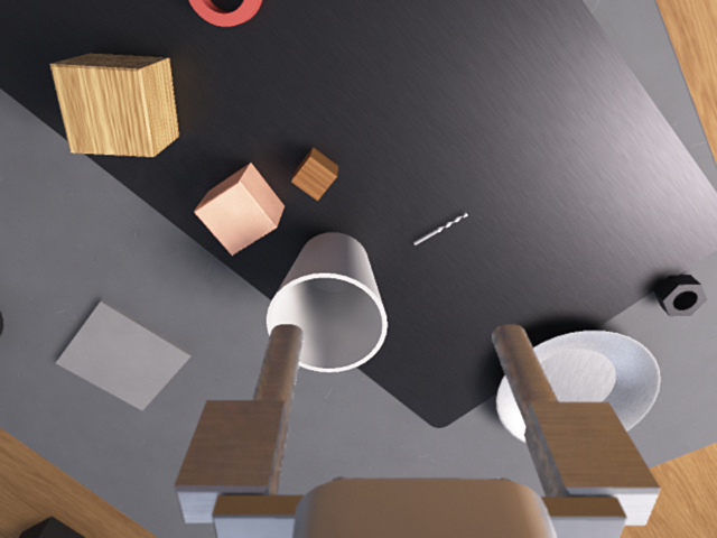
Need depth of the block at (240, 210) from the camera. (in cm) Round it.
Depth: 37 centimetres.
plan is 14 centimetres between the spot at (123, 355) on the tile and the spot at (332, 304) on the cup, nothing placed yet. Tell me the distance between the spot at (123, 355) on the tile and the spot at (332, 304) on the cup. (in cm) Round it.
The distance is about 22 centimetres.
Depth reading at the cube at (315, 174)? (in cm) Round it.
That's 38 centimetres.
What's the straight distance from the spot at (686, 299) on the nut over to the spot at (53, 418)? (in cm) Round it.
It comes to 64 centimetres.
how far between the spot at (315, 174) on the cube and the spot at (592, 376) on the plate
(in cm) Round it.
About 33 centimetres apart.
